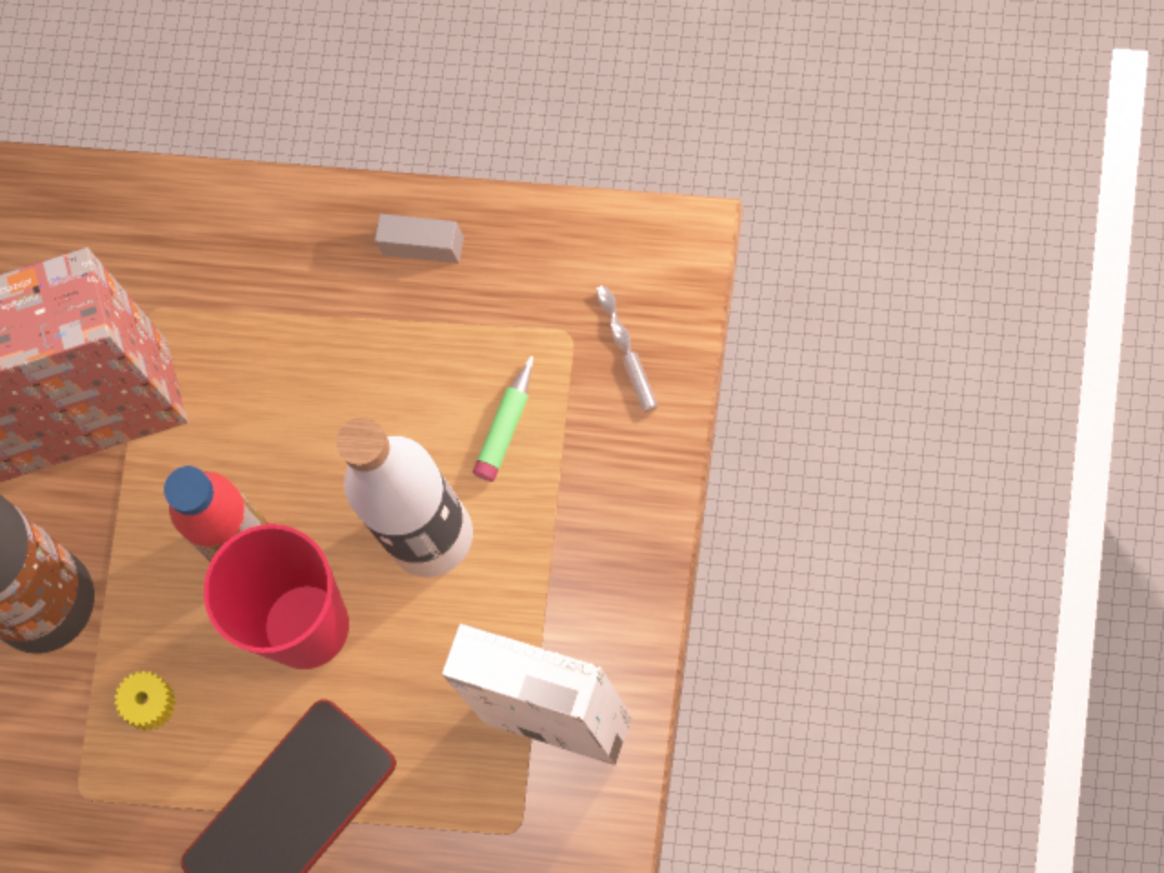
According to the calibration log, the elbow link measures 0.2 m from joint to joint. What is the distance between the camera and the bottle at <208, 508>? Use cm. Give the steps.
Physical span ≈ 4.5 cm
Endpoints: (182, 535), (231, 486)
Span in the image = √((231 − 182)² + (535 − 486)²) = 69 px
Focal length ≈ 3100 px
Depth = focal length × physical span ÷ span in the image = 3100 × 4.5 ÷ 69 = 202.2 cm
